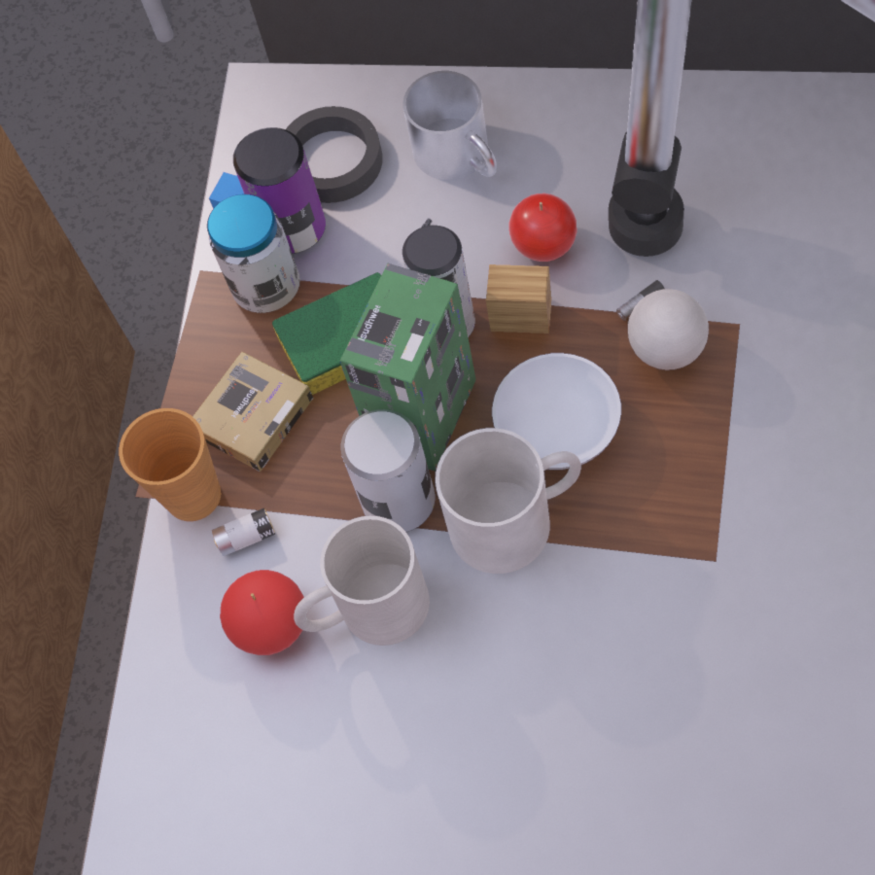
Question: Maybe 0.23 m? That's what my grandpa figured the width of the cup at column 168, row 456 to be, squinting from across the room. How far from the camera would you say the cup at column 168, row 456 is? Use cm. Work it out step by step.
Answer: Actual size ≈ 10.8 cm
Opposite edges: (135, 420), (218, 503)
Apparent size = √((218 - 135)² + (503 - 420)²) = 117 px
Focal length ≈ 1530 px
Depth = focal length · actual size / apparent size = 1530 · 10.8 / 117 = 141.2 cm
